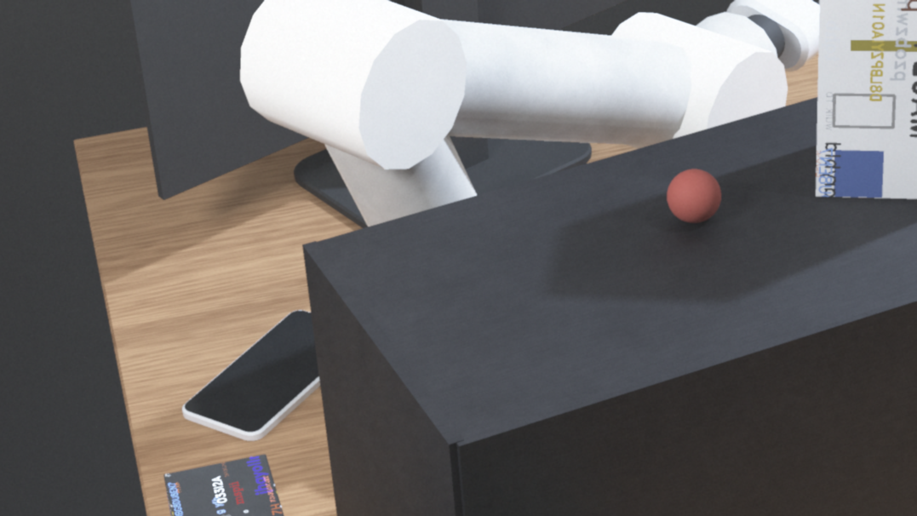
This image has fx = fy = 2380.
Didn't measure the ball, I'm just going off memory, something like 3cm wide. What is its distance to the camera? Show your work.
Real size ≈ 3.2 cm
Opposite edges: (667, 196), (720, 196)
Size in the image = 720 - 667 = 53 px
Distance = focal length · real size / size in the image = 2380 · 3.2 / 53 = 143.7 cm
